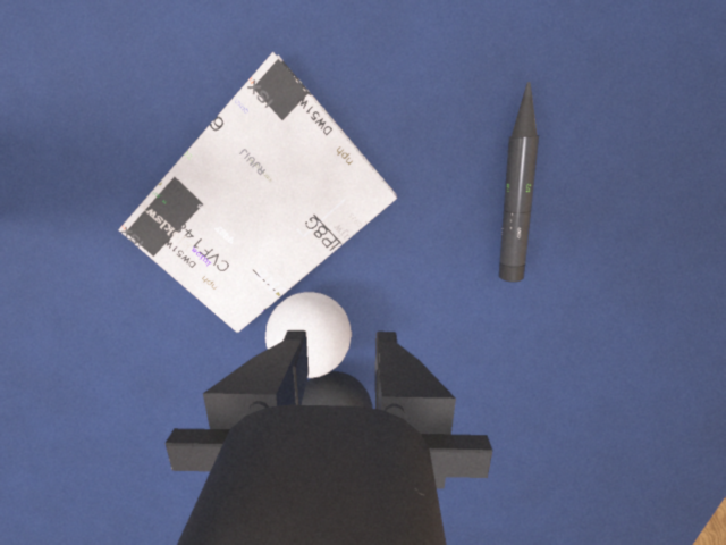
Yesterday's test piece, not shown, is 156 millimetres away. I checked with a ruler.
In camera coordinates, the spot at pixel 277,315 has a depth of 272 millimetres.
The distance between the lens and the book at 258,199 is 270 millimetres.
